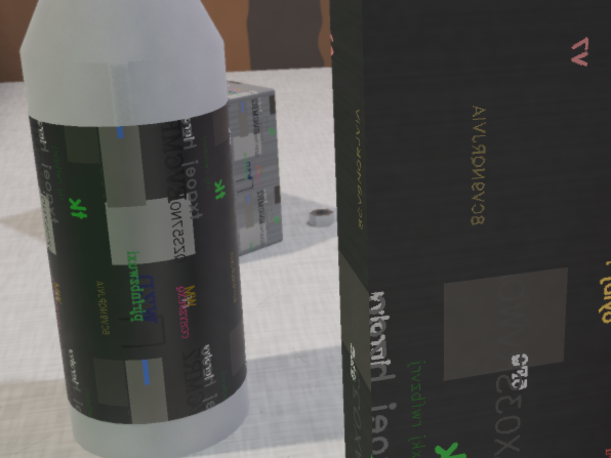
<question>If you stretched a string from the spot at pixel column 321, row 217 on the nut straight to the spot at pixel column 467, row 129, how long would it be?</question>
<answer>Estimated: 31 cm.</answer>
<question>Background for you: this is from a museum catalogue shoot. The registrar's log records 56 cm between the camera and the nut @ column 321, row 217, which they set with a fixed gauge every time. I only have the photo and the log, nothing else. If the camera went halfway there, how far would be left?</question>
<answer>Going by the figure you gave, it's 28 cm.</answer>
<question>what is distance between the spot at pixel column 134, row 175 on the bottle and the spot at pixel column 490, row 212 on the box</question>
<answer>I get 11 cm.</answer>
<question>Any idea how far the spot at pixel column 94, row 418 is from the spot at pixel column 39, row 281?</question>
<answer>Straight line: 18 cm.</answer>
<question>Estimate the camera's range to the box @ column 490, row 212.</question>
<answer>The depth is 26 cm.</answer>
